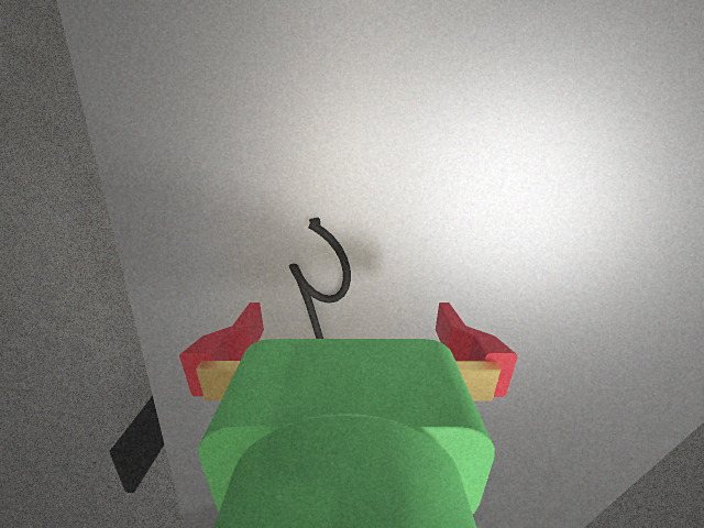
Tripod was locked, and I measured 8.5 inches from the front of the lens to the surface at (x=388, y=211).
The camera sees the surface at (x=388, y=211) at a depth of 8.5 inches.
